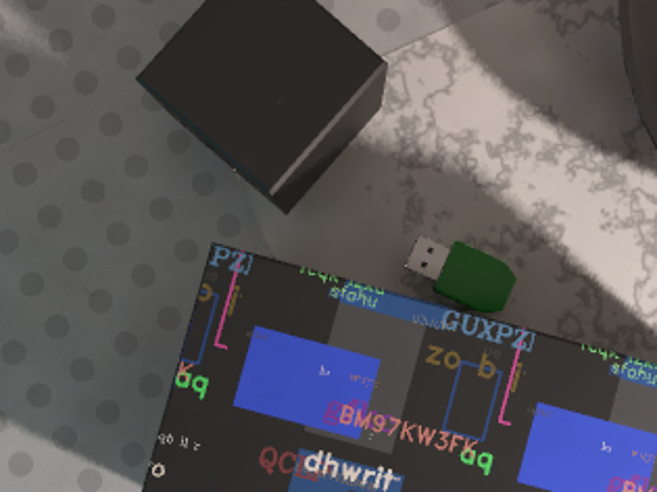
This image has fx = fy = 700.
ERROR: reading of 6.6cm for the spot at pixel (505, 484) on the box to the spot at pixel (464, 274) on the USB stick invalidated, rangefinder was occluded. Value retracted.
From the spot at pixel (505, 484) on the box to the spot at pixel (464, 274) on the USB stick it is 8.3cm.
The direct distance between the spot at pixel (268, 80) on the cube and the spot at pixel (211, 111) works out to 1.8cm.
